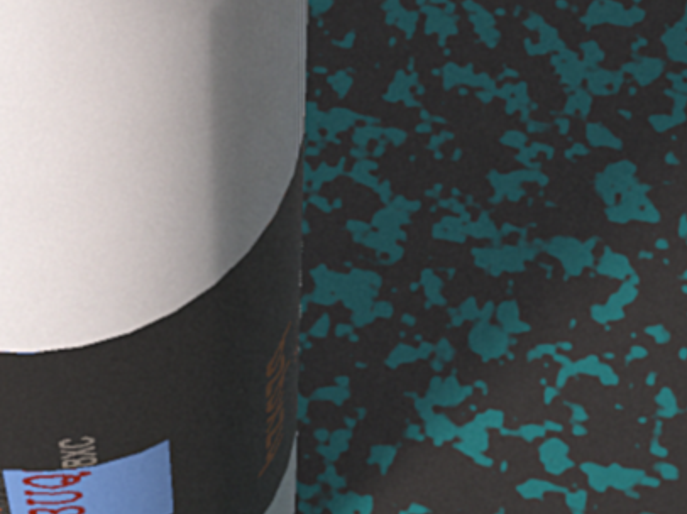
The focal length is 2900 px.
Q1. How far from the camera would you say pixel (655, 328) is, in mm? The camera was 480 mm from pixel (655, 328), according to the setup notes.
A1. 480 mm

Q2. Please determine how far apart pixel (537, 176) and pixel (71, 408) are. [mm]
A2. 154 mm

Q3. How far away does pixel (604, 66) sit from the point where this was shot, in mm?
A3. 503 mm

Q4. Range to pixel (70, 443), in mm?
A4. 367 mm

